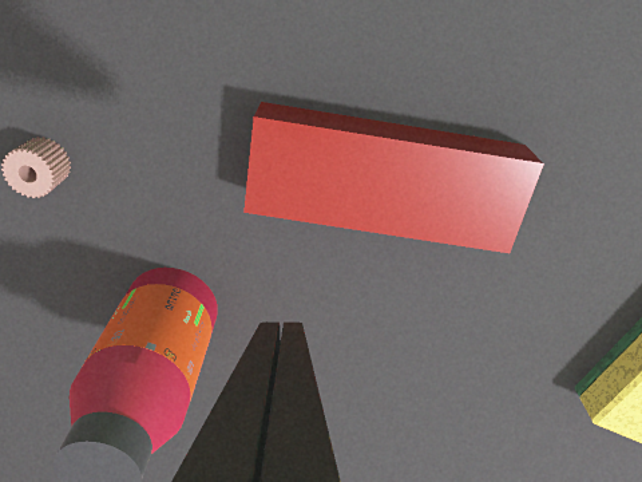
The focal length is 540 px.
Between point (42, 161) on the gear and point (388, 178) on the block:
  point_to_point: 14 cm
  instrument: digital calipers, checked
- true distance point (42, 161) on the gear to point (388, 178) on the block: 14 cm
